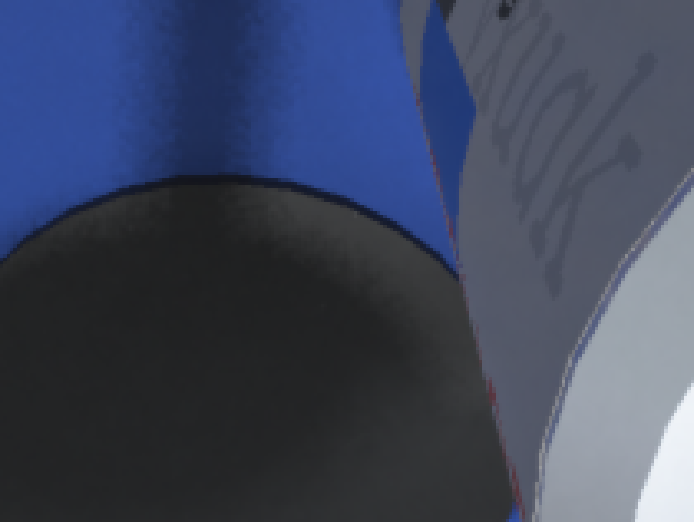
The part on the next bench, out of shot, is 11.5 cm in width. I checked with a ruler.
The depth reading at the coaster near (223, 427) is 20 cm.
